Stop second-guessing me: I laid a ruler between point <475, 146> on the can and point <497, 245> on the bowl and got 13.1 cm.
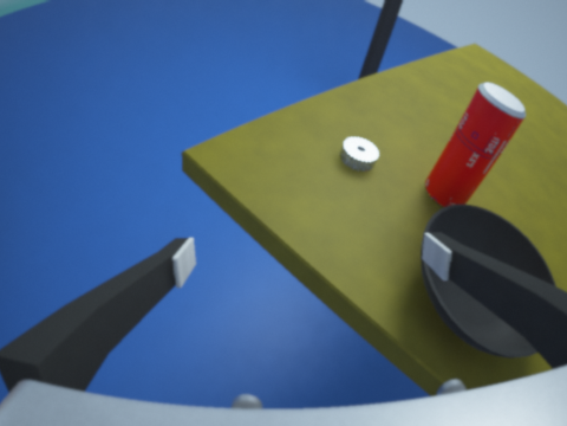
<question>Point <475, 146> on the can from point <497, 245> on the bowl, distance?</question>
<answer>It's 13.1 cm, as stated.</answer>
